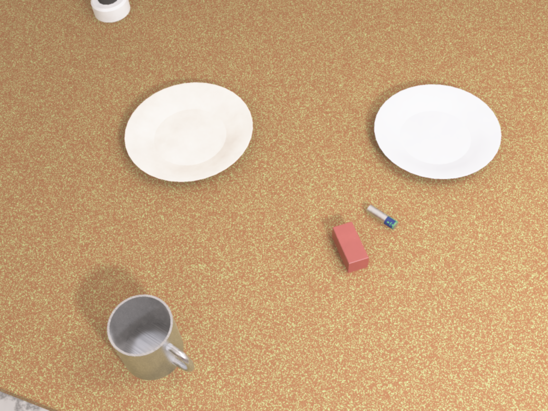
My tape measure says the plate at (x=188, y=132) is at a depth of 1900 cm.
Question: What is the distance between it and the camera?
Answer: That 1900 cm doesn't fit this picture. I'd estimate 115.3 cm.

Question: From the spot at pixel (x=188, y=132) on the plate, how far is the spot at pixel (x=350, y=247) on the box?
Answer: Approximately 36.2 cm.

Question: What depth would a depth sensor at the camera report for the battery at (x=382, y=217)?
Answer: Approximately 102.6 cm.

